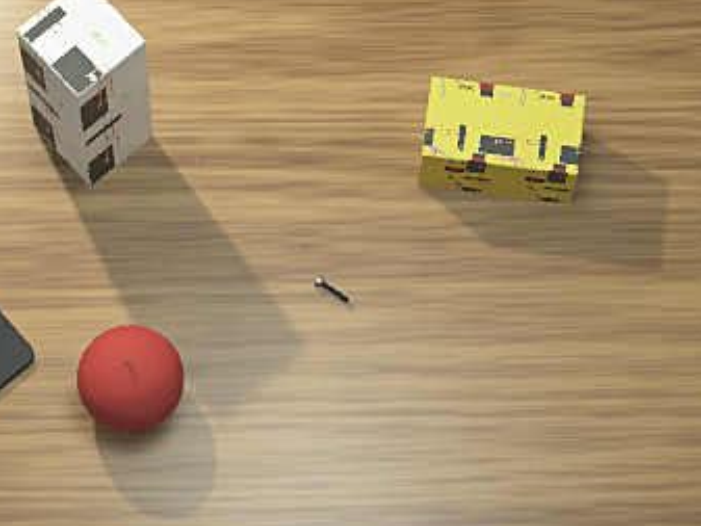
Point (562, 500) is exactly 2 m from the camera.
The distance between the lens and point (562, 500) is 2 m.
